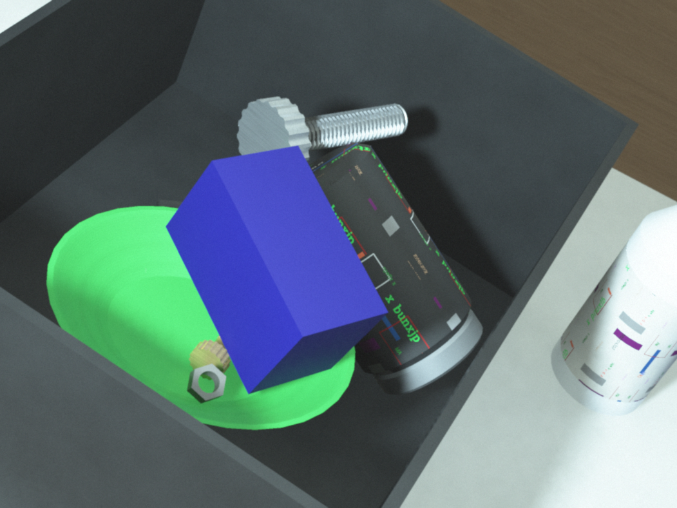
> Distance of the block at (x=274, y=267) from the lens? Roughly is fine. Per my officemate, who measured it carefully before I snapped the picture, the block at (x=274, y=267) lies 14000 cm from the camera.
About 66 cm, going by the photo. Is 14000 cm a typo?
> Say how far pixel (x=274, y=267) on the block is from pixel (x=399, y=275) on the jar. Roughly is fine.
16 cm
